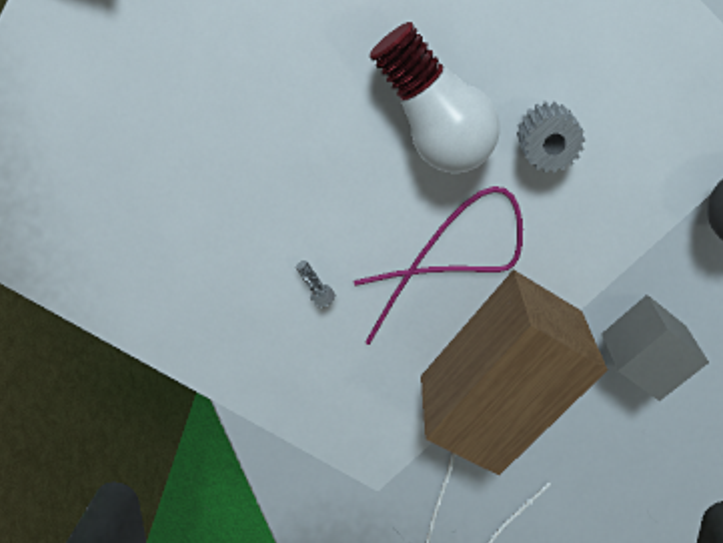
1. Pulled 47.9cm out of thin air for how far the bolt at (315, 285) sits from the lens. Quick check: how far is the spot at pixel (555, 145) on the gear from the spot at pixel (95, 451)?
78.4cm
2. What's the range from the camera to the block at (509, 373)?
38.8cm
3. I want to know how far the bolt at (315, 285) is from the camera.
41.8cm
